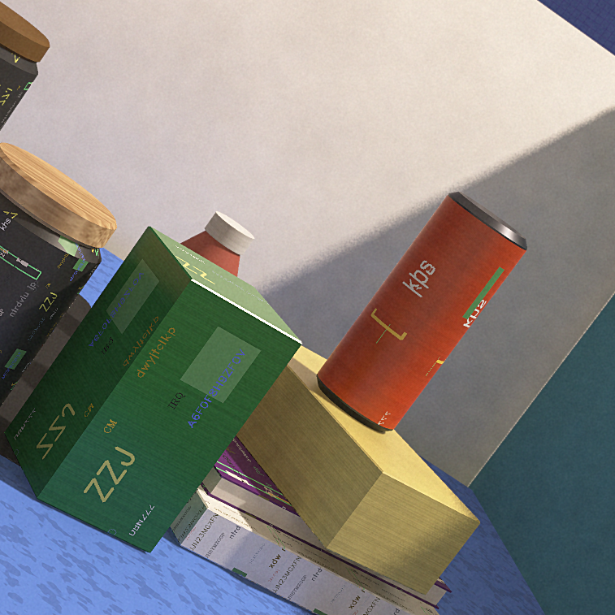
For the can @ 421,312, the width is 52 millimeters.
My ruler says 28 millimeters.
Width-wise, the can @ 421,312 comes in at 28 millimeters.
